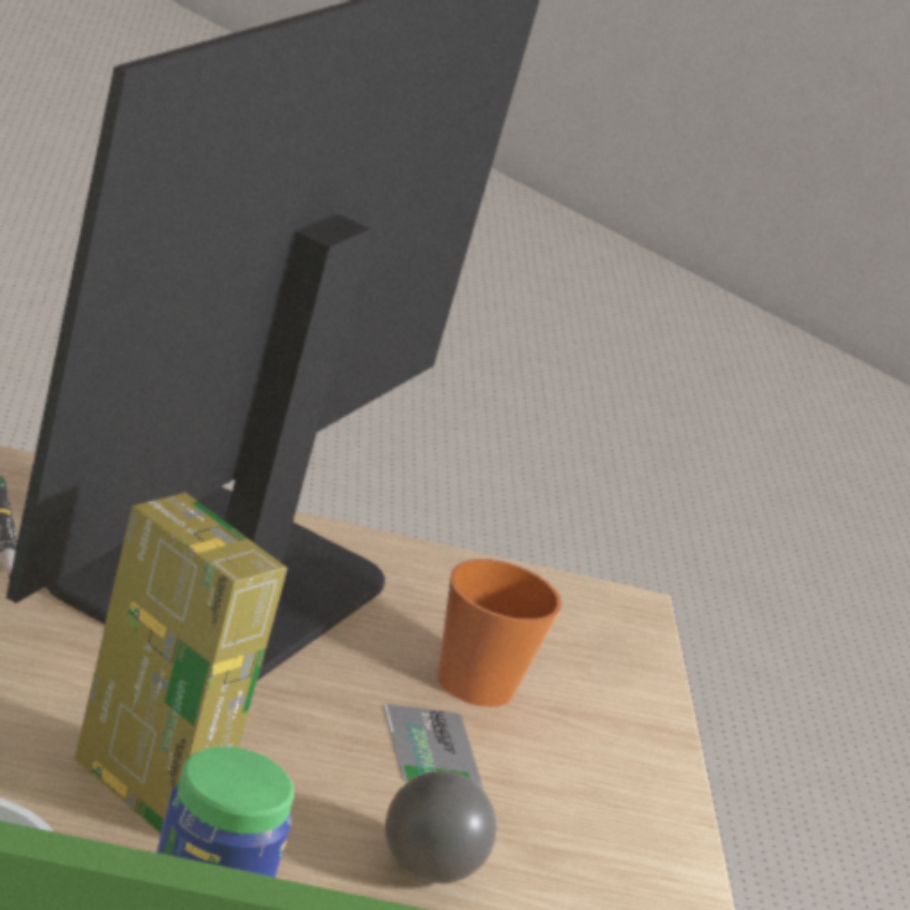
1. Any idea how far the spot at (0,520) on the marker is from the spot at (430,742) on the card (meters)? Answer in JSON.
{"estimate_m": 0.34}
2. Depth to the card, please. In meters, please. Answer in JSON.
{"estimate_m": 1.55}
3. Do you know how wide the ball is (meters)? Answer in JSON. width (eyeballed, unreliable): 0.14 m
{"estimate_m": 0.06}
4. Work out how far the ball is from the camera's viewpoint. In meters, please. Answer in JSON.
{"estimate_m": 1.38}
